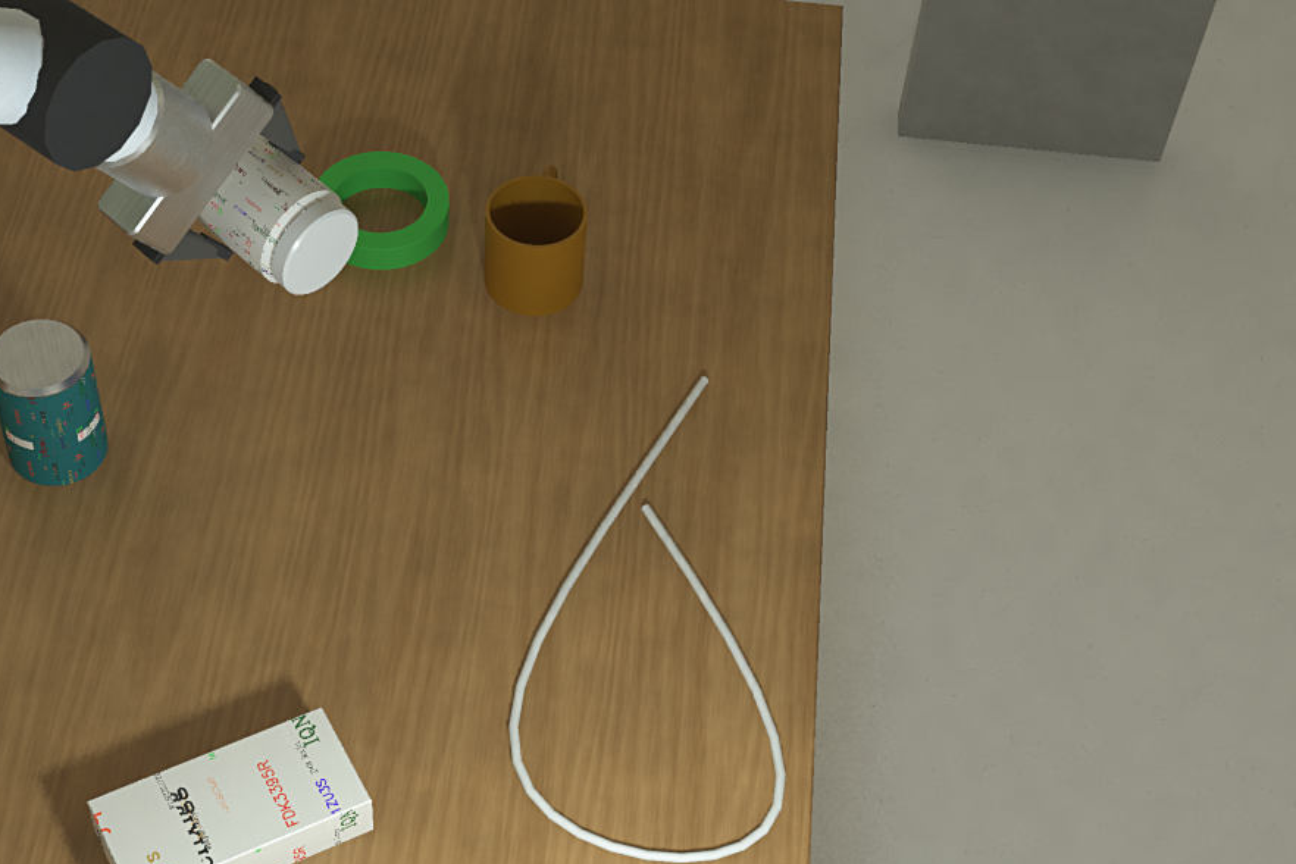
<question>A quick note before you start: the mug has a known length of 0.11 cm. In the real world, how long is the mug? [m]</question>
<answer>About 0.11 m, going by the photo. Is 0.11 cm a typo?</answer>
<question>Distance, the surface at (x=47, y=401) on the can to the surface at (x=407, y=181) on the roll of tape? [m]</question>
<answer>0.41 m</answer>
